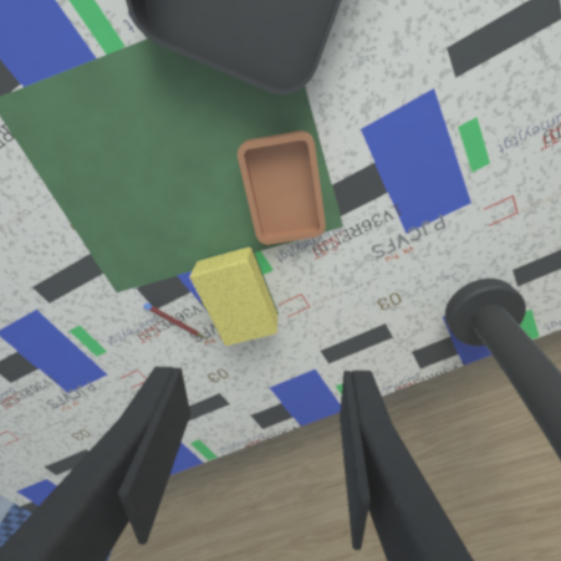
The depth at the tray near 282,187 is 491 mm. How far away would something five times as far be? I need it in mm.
2455
